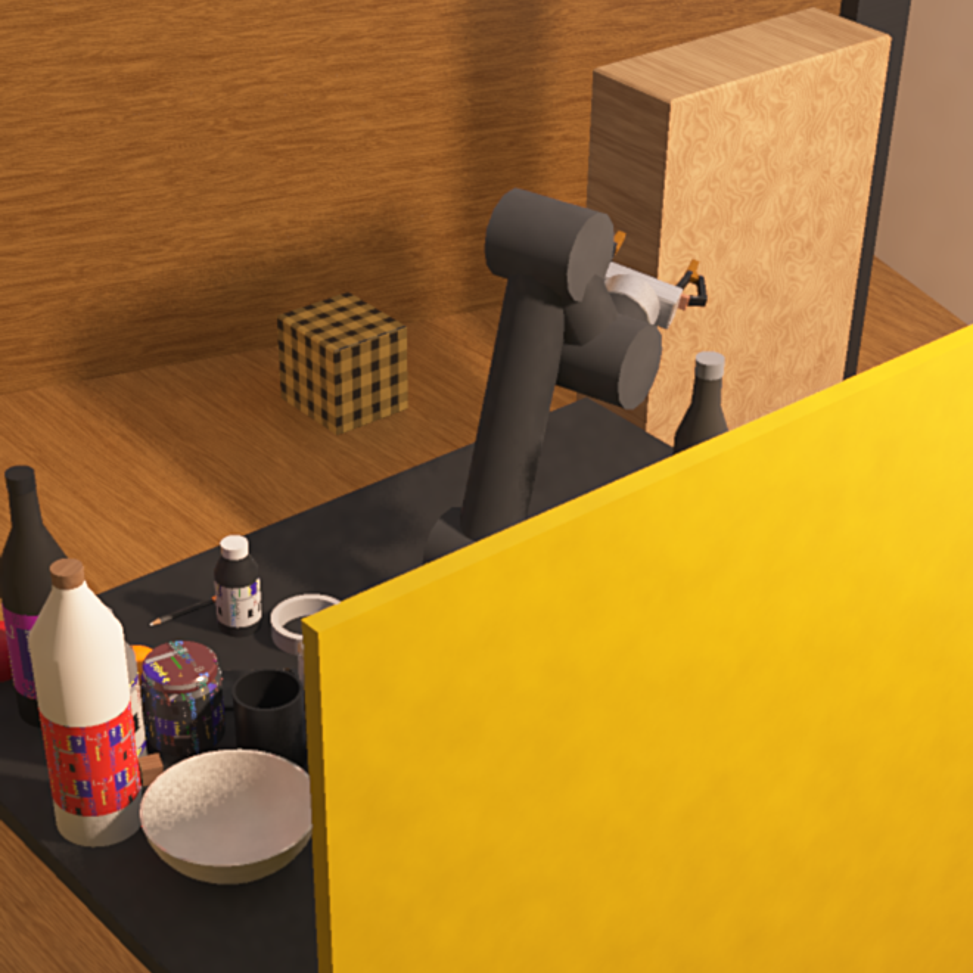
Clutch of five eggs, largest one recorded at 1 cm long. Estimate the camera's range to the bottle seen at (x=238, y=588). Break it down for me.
Real span ≈ 12.1 cm
Edges: (233, 535), (240, 635)
Apparent span = √((240 − 233)² + (635 − 535)²) = 100 px
Focal length ≈ 1960 px
Distance = focal length × real span / apparent span = 1960 × 12.1 / 100 = 237.2 cm
